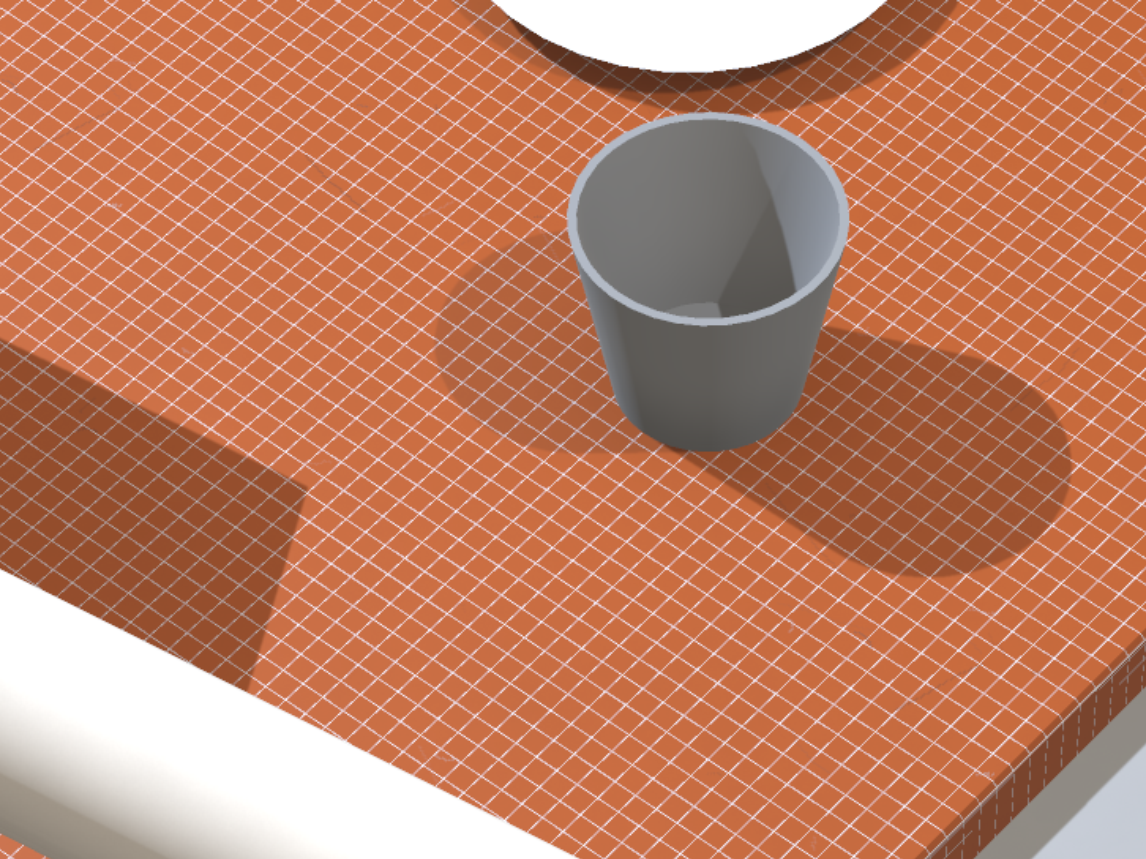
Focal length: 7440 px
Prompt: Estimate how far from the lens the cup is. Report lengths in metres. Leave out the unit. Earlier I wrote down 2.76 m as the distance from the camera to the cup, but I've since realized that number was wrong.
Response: 2.41

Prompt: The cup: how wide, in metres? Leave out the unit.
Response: 0.08

